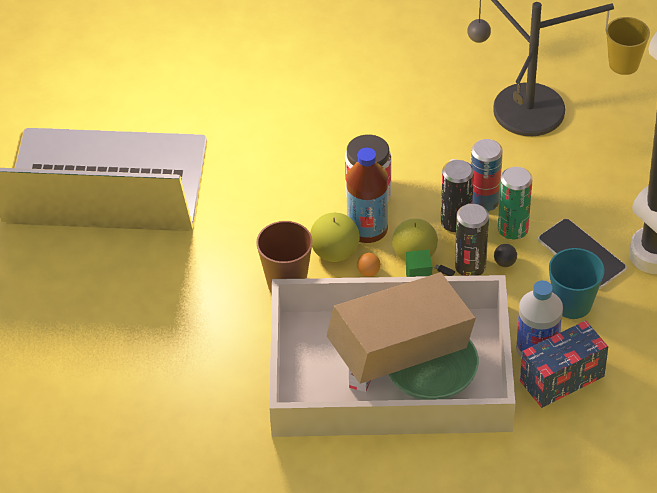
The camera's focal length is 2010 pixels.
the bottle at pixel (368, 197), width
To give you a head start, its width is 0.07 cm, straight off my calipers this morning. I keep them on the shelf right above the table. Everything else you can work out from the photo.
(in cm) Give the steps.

0.07 cm can't be right, so I'll go by the picture.
Depth ≈ 334.2 cm
Edge pixels: (346, 195), (387, 195)
Apparent size = 387 − 346 = 41 px
Physical size = depth × apparent size / focal length = 334.2 × 41 / 2010 = 6.8 cm
